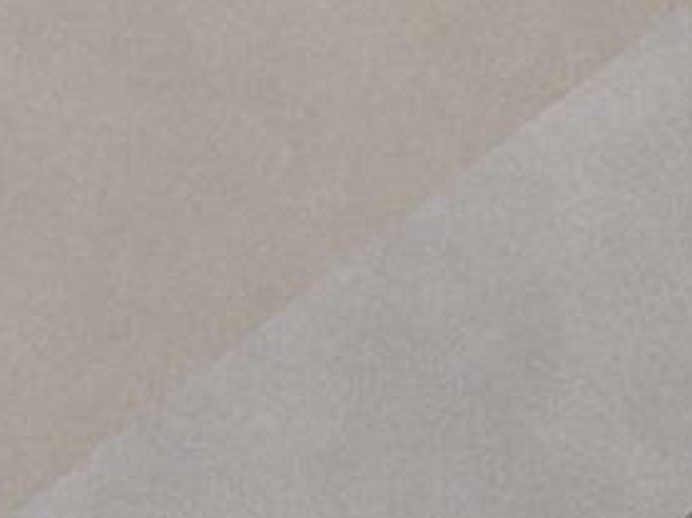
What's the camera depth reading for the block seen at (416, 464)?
16 centimeters
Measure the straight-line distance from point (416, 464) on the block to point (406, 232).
3 centimeters
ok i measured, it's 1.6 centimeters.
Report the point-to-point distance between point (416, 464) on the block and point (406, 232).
1.6 centimeters
